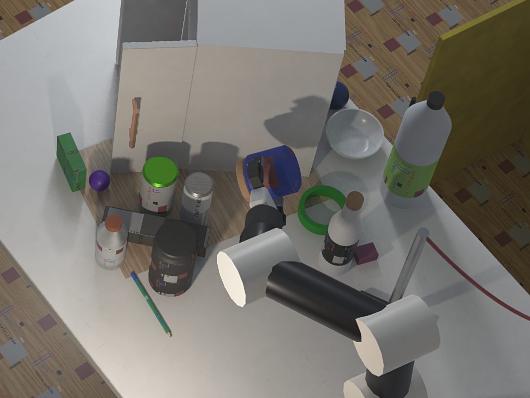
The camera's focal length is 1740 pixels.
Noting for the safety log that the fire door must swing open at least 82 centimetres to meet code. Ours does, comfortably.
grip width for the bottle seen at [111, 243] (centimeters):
5
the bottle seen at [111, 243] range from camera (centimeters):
309
